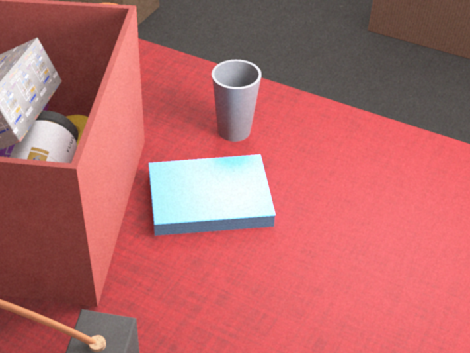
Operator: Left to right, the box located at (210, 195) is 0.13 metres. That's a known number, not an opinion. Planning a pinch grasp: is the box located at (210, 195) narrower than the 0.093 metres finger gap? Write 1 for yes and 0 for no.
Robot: 0
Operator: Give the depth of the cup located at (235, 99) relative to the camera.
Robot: 0.883 metres
